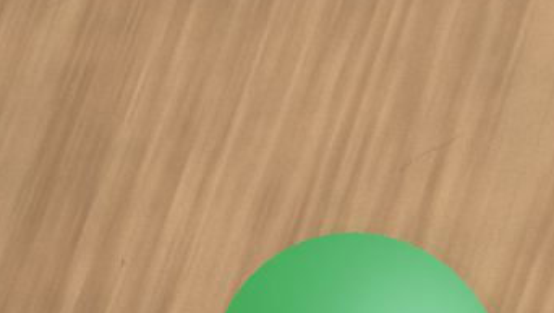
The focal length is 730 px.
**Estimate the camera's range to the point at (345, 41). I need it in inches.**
About 9.6 inches

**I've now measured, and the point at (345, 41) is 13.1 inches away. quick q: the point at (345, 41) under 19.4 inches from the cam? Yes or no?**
Yes

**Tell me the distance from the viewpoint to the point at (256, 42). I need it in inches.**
About 13.5 inches

